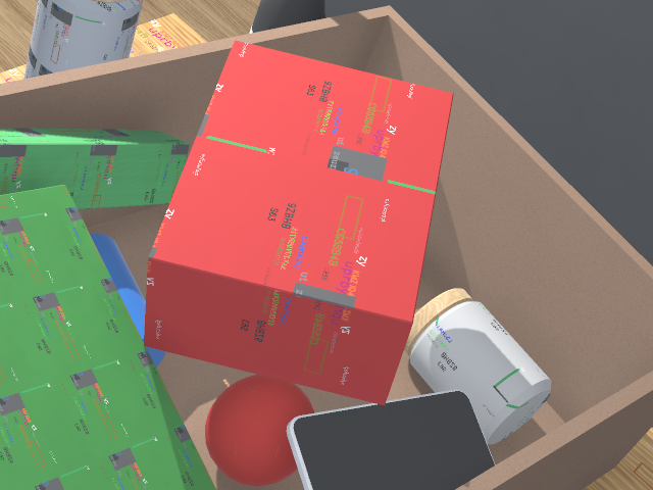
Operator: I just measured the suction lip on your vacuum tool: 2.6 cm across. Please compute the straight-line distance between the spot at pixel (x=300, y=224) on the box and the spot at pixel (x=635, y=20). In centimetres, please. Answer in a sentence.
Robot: That's roughly 57.5 cm.
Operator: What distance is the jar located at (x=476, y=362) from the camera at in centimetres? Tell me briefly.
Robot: Maybe 87.2 cm.
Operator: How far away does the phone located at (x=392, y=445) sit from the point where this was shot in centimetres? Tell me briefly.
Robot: Around 78.9 cm.
